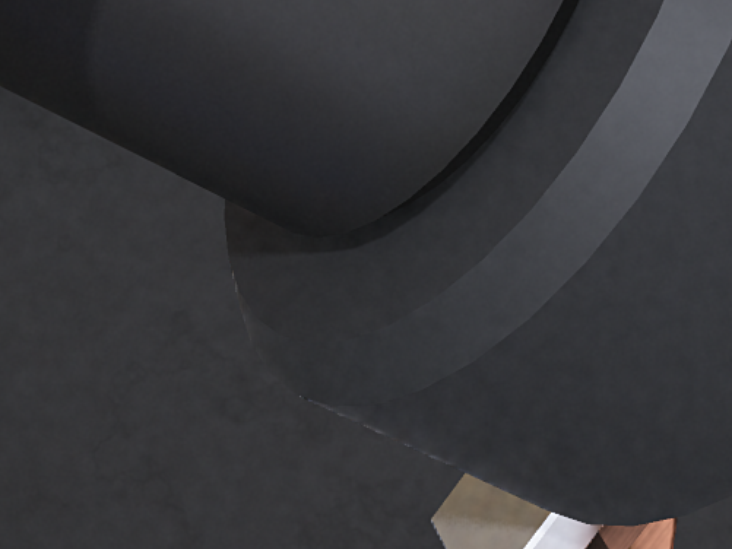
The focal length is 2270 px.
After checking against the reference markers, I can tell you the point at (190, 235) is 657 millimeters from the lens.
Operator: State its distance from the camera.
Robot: 657 millimeters
